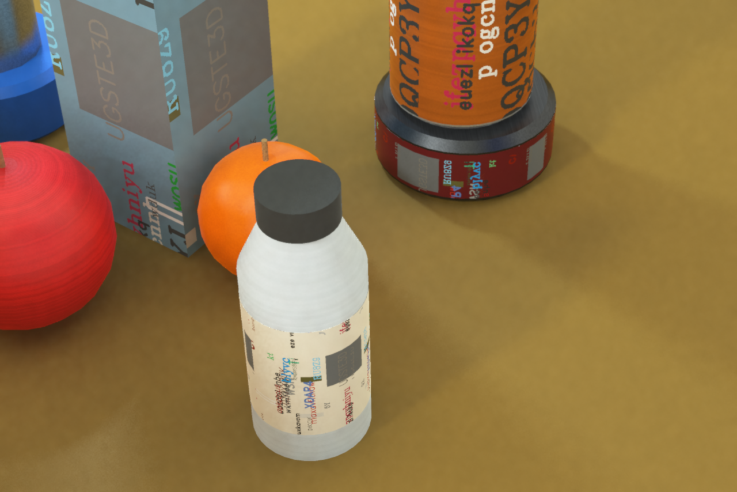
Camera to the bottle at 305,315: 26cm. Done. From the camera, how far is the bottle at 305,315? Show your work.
Distance from the camera = 26.0 cm (from the question)
Answer: 26.0 cm
